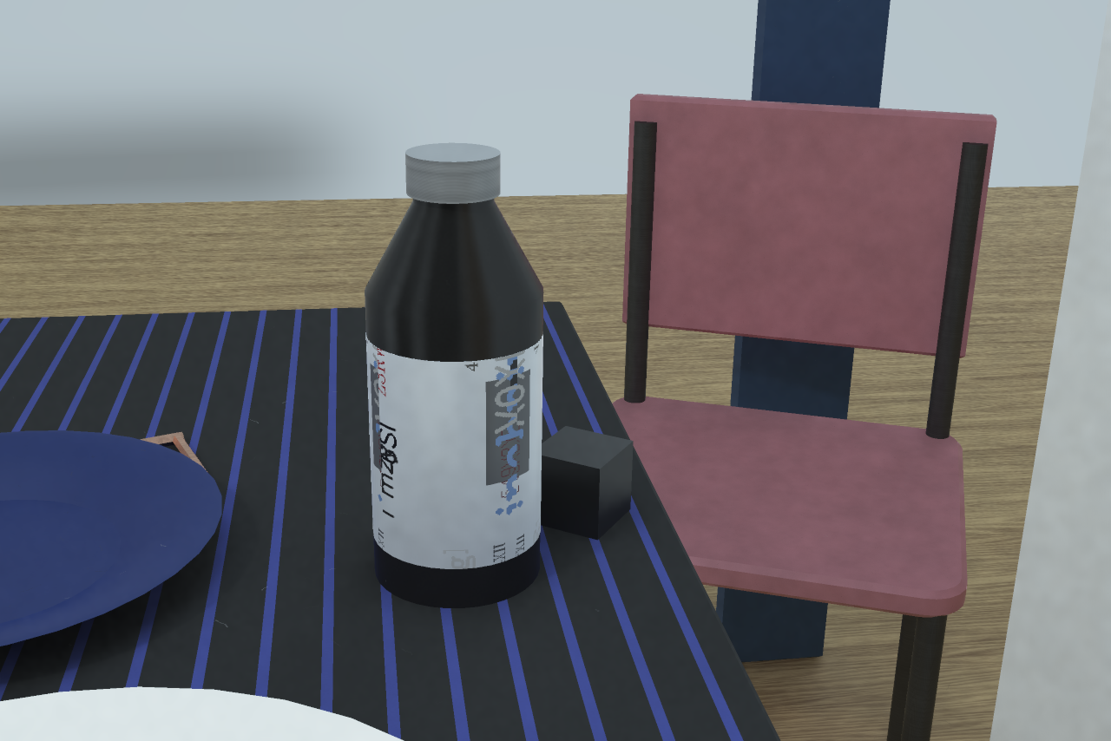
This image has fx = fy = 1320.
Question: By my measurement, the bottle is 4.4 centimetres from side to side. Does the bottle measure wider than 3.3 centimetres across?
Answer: Yep.

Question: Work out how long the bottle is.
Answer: 11.9 centimetres.

